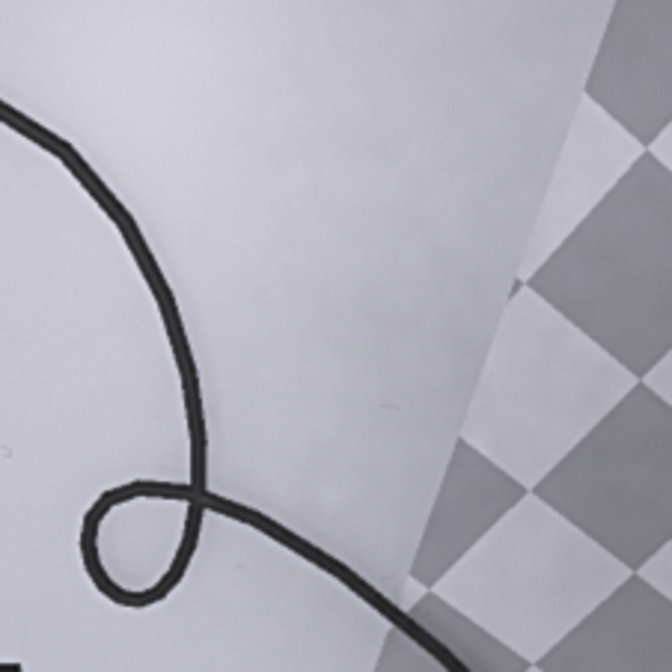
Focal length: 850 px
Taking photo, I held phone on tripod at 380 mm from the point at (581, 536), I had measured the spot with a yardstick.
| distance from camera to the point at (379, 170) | 333 mm |
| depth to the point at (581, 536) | 380 mm |
